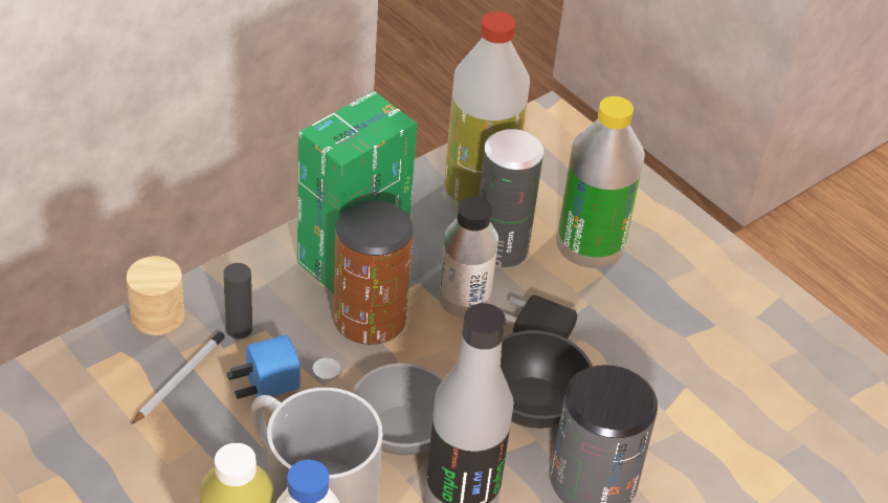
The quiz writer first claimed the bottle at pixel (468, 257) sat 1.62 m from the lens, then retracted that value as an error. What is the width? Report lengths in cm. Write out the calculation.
Distance from the camera ~ 142.2 cm
Edges: (442, 254), (495, 260)
Span in the image = sqrt((495 - 442)**2 + (260 - 254)**2) = 53 px
Focal length ~ 1610 px
Physical span = distance from the camera * span in the image / focal length = 142.2 * 53 / 1610 = 4.7 cm
